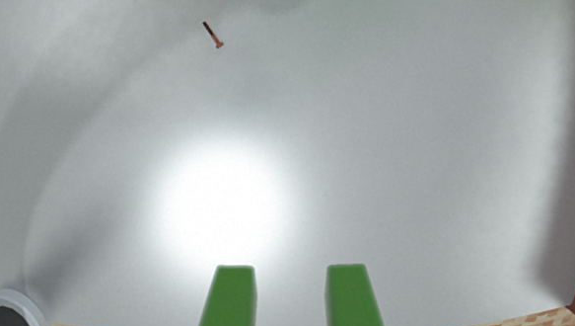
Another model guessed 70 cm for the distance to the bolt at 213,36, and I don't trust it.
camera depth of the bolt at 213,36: 32.9 cm
